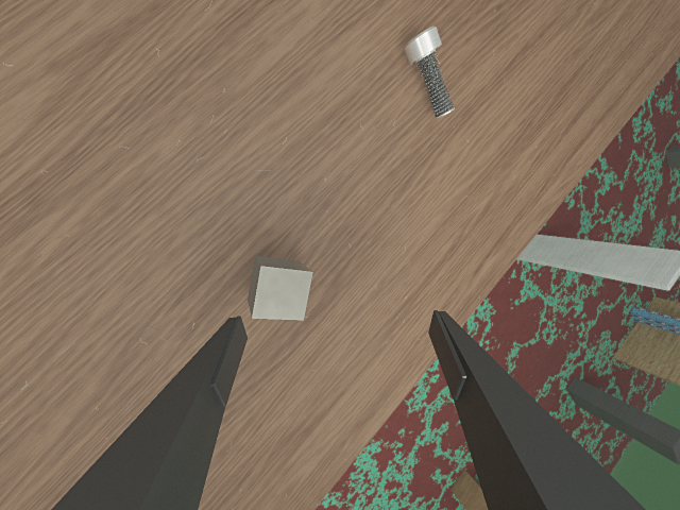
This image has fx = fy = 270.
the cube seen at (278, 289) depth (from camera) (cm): 17
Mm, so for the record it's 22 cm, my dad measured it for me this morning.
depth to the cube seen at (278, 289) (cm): 22
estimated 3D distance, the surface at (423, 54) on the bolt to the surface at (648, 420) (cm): 364.3
